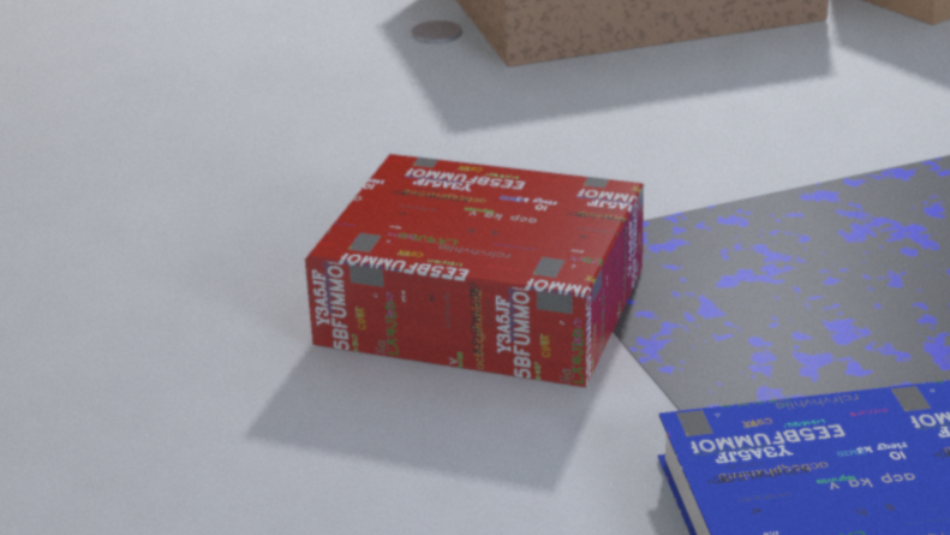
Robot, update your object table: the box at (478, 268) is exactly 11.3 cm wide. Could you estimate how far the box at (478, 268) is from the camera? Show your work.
Actual span = 11.3 cm, as given
Edge pixels: (320, 240), (632, 288)
Apparent span = sqrt((632 - 320)^2 + (288 - 240)^2) = 316 px
Focal length: about 1700 px
Depth = focal length * actual span / apparent span = 1700 * 11.3 / 316 = 60.8 cm
